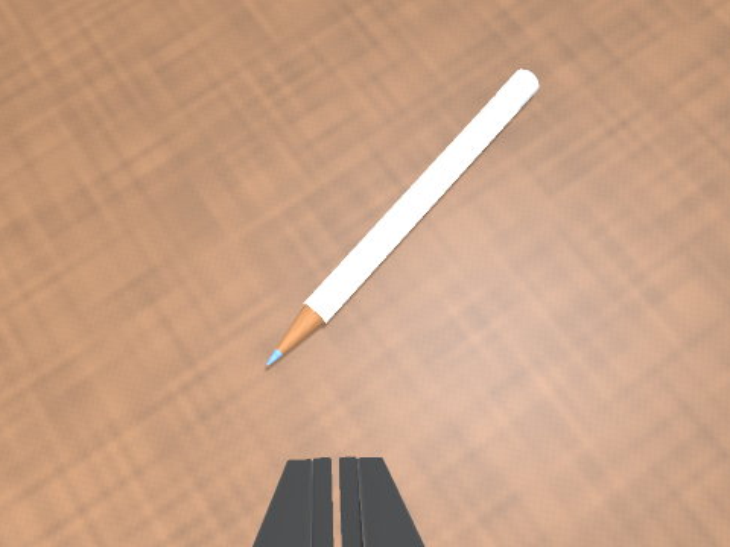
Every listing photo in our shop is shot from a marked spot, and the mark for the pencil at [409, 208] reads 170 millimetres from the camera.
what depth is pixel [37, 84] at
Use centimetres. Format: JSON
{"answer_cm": 18.8}
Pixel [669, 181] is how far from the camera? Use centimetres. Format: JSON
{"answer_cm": 17.8}
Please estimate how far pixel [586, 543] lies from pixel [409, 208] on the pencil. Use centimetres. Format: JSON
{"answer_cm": 8.1}
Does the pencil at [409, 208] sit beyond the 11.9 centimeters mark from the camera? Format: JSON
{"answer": true}
